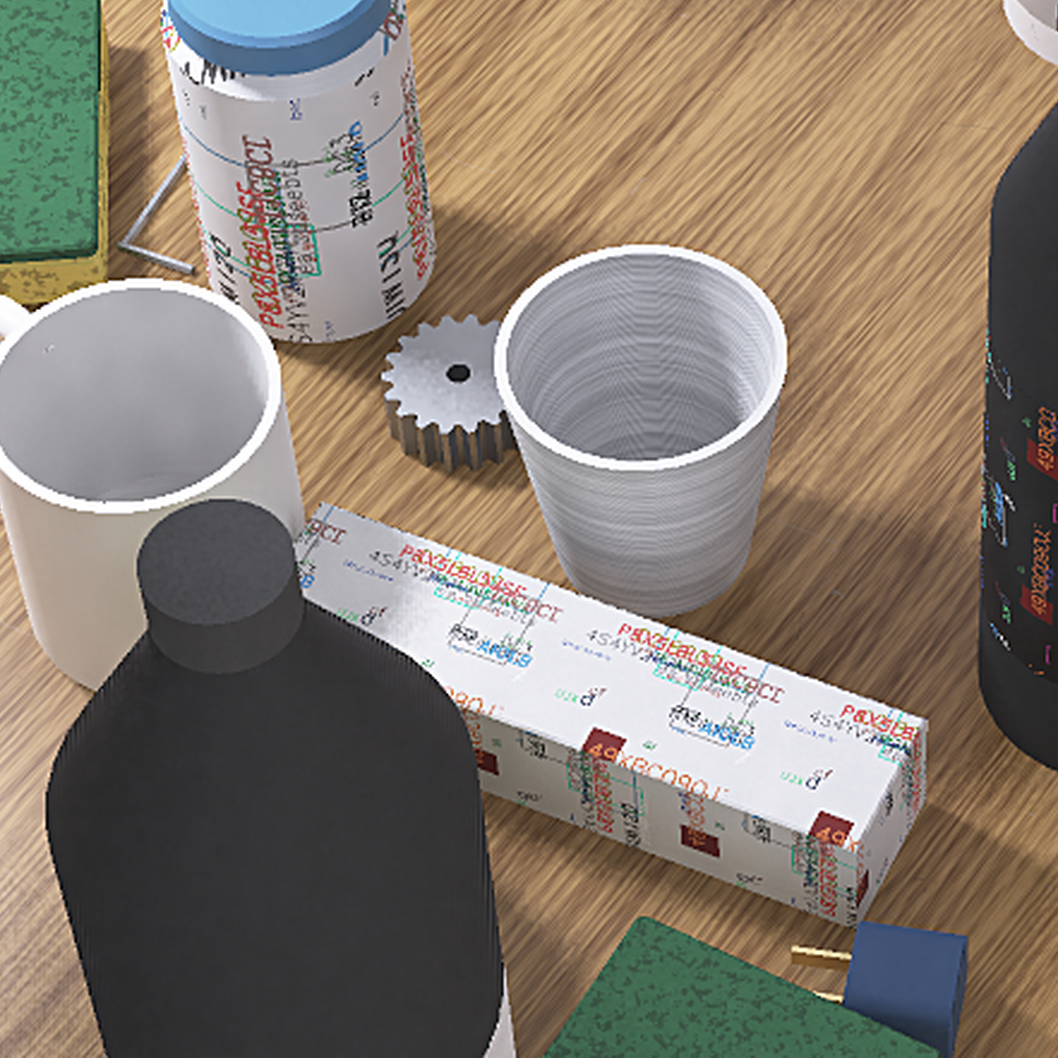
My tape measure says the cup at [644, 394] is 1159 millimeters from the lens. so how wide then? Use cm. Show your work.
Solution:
Depth = 115.9 cm (your figure)
Opposite edges: (502, 400), (768, 453)
Apparent size = √((768 - 502)² + (453 - 400)²) = 271 px
Focal length ≈ 4380 px
Physical size = depth × apparent size / focal length = 115.9 × 271 / 4380 = 7.2 cm
